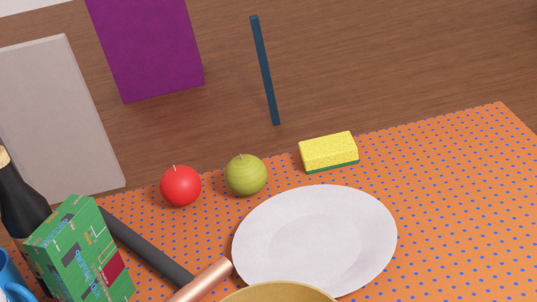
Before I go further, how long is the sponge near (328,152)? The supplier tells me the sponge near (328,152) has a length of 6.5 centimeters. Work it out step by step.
Actual size = 6.5 cm (as stated)
There's nothing to calculate: the length is 6.5 cm.
